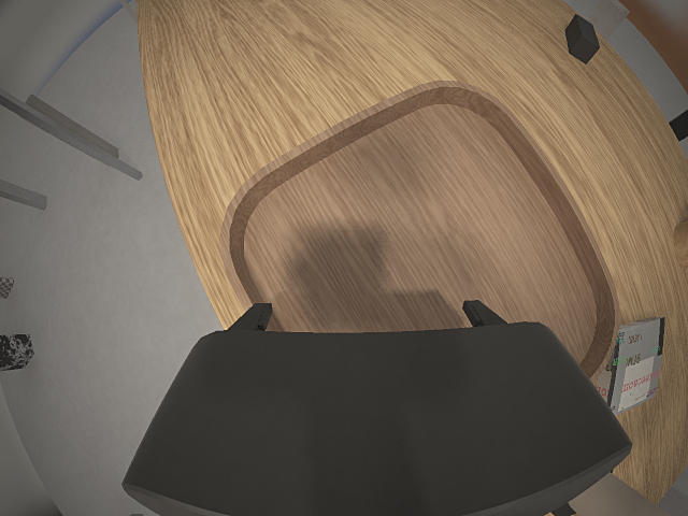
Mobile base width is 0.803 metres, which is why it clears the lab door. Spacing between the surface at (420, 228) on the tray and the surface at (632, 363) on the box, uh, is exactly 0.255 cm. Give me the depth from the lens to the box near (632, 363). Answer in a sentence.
The depth is 0.15 metres.
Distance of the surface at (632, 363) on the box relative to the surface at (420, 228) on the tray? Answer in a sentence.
That 0.255 cm doesn't fit this picture. I'd estimate 0.255 metres.
